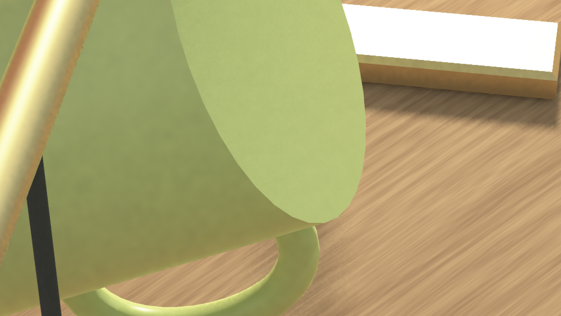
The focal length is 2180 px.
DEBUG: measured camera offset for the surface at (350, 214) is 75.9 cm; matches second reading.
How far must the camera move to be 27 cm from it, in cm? 48.9
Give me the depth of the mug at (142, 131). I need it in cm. 50.1
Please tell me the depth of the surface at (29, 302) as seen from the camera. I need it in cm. 55.7
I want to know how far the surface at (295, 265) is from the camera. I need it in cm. 57.9
